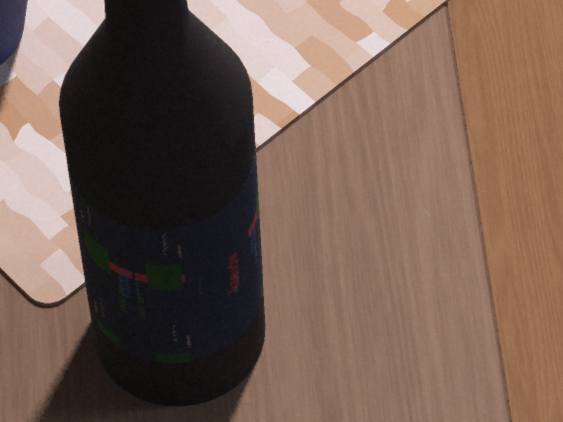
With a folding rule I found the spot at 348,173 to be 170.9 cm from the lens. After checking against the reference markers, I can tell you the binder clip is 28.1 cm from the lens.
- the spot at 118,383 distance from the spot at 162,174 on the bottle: 22.9 cm
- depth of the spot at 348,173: 170.9 cm
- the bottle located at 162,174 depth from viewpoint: 144.3 cm
